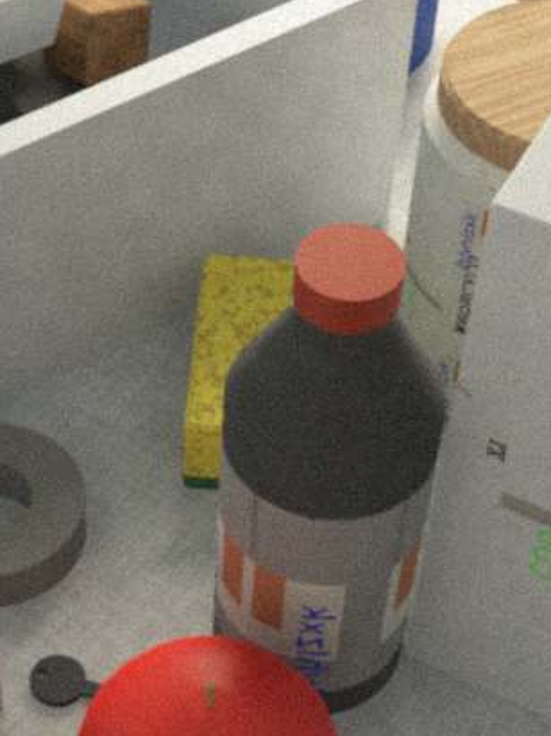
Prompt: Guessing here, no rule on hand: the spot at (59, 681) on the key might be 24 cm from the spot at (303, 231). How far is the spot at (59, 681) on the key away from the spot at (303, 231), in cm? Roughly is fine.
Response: They're about 23 cm apart.

